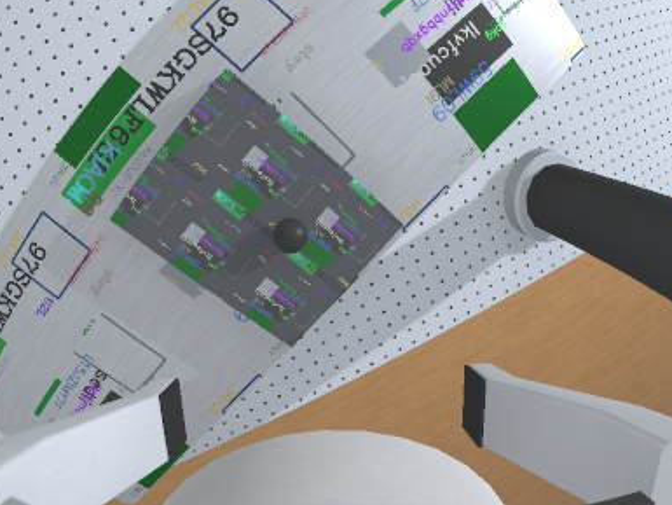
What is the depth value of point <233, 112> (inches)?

11.7

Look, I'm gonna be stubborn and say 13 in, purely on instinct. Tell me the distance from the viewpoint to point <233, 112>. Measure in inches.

11.7

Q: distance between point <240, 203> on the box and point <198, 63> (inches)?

4.5

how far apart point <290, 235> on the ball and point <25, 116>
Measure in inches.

9.3

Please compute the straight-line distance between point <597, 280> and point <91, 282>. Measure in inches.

69.3

